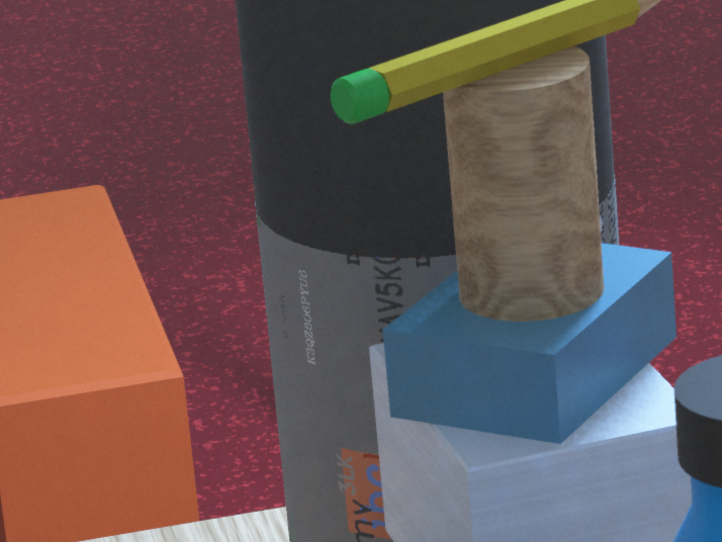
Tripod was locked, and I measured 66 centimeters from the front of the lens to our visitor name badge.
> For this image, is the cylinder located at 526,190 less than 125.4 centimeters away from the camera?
Yes
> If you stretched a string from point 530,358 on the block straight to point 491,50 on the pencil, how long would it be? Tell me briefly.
Straight line: 6.6 centimeters.
